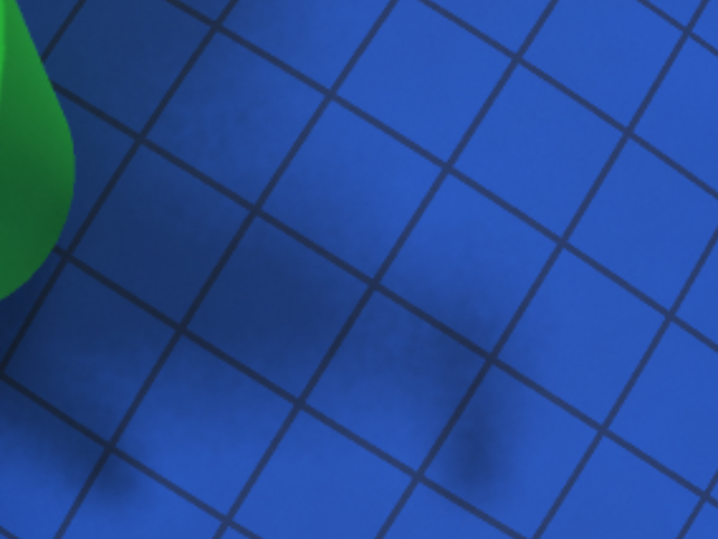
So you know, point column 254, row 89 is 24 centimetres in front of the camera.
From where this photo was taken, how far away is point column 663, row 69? 24.5 centimetres
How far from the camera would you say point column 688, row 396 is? 24 centimetres
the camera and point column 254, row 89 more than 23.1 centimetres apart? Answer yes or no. yes
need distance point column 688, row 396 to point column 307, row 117 12.3 centimetres
